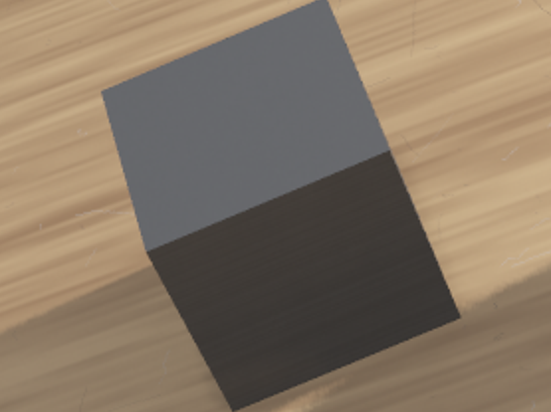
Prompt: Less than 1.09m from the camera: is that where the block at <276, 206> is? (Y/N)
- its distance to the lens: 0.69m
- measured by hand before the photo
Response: Y

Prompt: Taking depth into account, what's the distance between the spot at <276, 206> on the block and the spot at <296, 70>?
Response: about 0.051m

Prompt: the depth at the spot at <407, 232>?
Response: about 0.708m

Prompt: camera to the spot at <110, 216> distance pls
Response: about 0.816m

